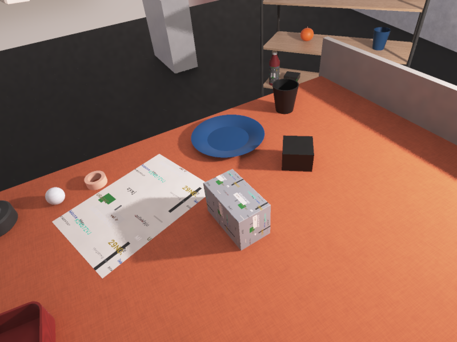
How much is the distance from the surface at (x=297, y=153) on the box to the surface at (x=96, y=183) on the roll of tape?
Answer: 0.473 m
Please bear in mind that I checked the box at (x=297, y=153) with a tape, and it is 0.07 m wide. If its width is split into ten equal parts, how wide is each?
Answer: 0.007 m
